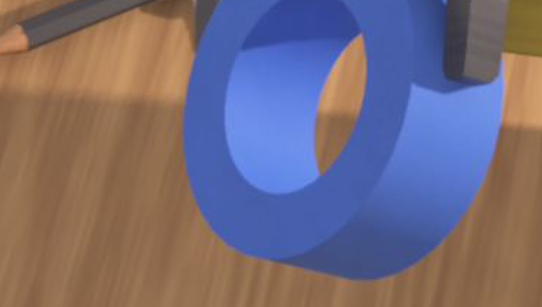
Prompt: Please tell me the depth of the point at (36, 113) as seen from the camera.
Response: about 897 millimetres

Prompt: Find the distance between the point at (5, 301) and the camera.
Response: about 846 millimetres

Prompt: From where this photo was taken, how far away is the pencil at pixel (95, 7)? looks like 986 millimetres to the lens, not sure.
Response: about 917 millimetres

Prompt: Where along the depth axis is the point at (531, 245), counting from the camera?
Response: about 861 millimetres

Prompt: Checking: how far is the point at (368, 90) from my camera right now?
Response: about 438 millimetres

